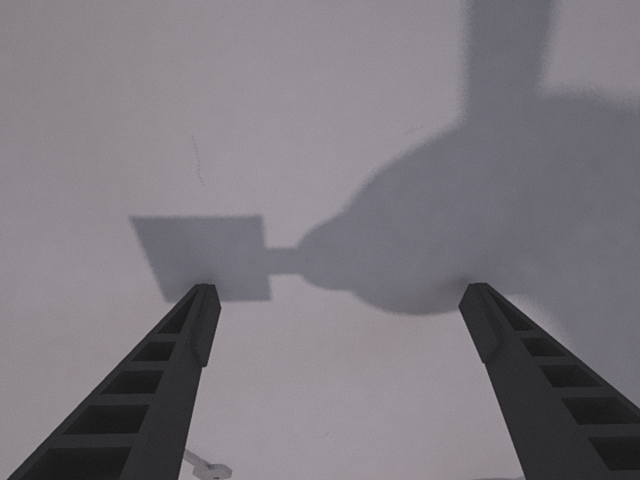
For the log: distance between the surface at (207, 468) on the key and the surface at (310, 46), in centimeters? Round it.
about 23 centimeters
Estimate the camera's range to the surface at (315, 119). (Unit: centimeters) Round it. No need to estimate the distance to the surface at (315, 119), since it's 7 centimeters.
7 centimeters
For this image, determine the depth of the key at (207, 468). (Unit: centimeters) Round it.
about 21 centimeters
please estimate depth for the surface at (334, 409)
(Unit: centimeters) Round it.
about 16 centimeters
